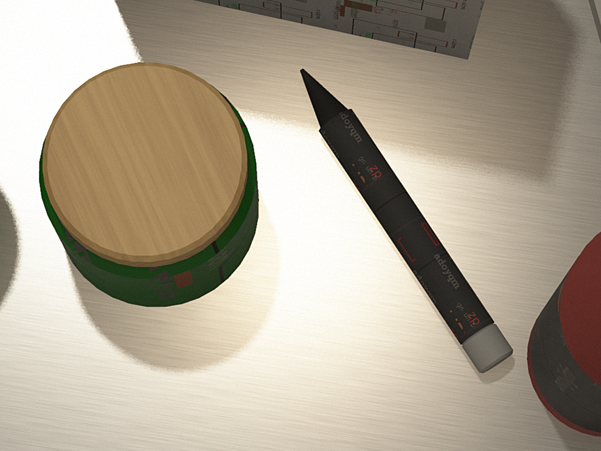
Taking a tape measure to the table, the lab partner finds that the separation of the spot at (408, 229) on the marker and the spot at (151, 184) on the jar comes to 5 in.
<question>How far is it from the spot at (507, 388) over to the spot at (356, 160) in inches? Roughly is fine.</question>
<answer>around 4 in</answer>
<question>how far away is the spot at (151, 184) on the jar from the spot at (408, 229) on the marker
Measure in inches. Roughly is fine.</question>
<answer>5 in</answer>
